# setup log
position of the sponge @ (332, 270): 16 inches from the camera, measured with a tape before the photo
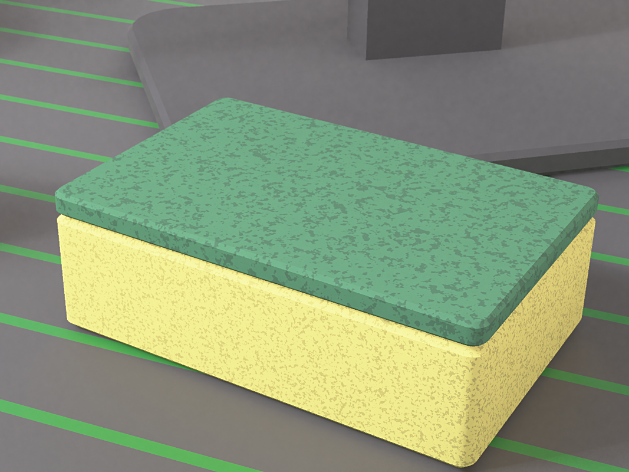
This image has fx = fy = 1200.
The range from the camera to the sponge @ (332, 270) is 16 inches.
